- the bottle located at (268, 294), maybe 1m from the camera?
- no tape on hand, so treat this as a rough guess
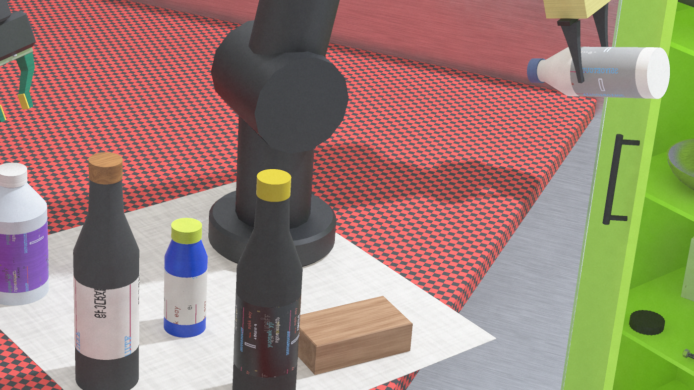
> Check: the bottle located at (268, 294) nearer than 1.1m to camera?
No
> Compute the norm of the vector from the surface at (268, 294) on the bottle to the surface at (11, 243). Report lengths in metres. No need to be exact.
~0.3m
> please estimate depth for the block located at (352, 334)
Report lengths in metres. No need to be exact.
Its depth is about 1.5m.
